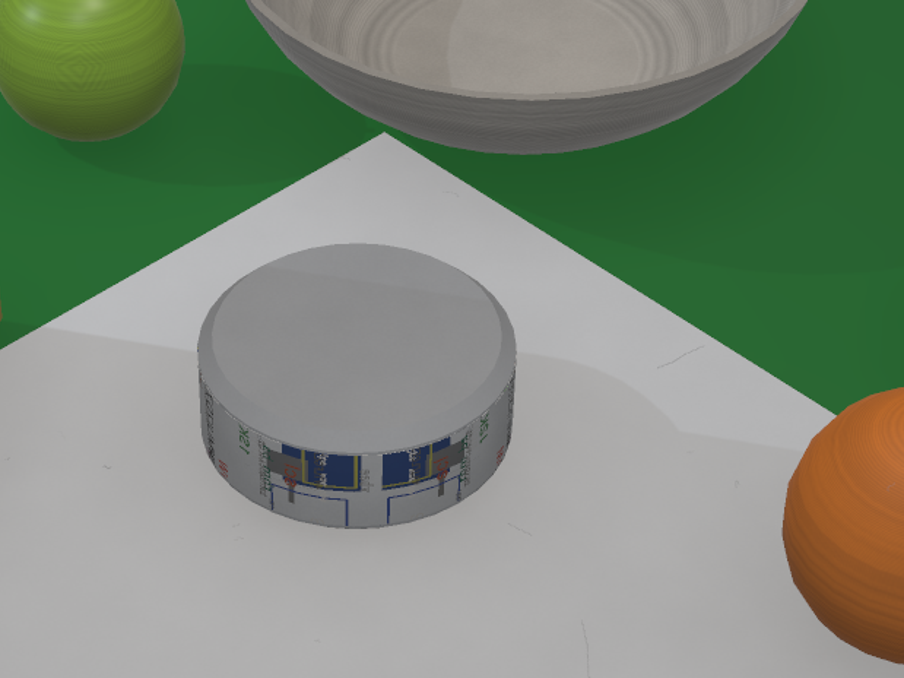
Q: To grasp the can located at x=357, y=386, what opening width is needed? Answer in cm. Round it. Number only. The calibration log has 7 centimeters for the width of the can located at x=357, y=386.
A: 7
